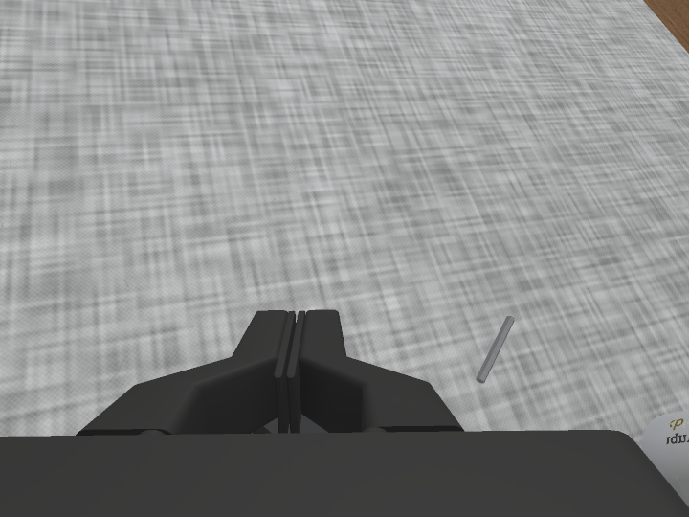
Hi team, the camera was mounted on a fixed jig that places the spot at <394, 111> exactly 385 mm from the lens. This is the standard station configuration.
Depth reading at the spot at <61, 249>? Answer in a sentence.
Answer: That's 260 mm.
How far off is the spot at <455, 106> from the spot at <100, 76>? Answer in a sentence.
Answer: I get 299 mm.
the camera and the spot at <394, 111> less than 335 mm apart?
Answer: no
